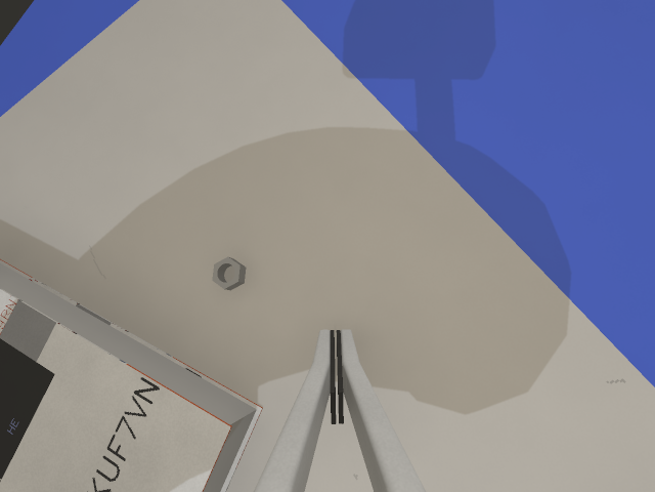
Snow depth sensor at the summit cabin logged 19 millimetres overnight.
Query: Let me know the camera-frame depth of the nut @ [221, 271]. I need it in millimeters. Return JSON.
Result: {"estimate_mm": 172}
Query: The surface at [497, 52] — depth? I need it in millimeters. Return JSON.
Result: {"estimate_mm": 170}
